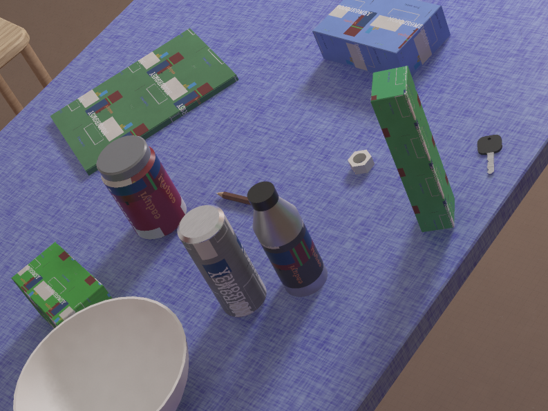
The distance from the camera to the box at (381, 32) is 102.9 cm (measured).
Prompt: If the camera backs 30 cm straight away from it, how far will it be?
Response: 132.9 cm

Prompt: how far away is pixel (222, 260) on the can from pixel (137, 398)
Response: approx. 13.2 cm

